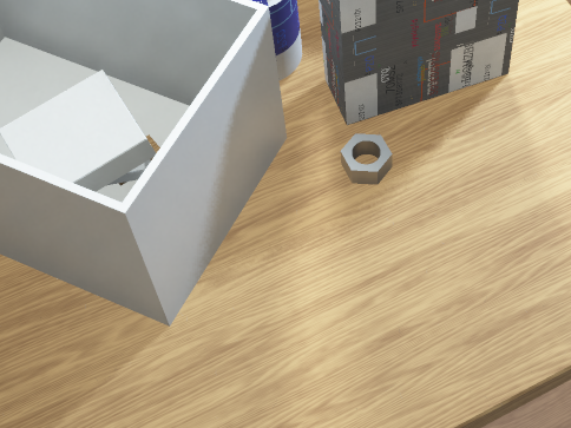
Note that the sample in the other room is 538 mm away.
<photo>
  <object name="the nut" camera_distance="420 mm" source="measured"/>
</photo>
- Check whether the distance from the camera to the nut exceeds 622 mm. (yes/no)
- no
